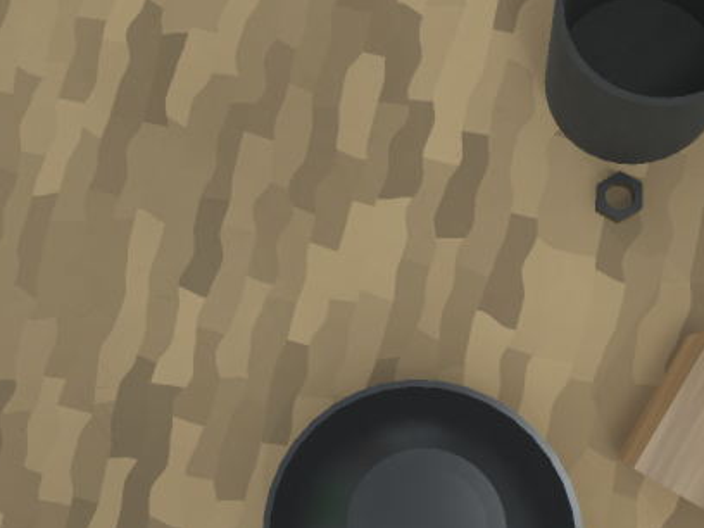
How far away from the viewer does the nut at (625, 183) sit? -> 40.2cm
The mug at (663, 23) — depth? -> 41.1cm
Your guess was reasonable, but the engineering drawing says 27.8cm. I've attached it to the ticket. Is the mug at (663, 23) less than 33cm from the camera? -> Yes
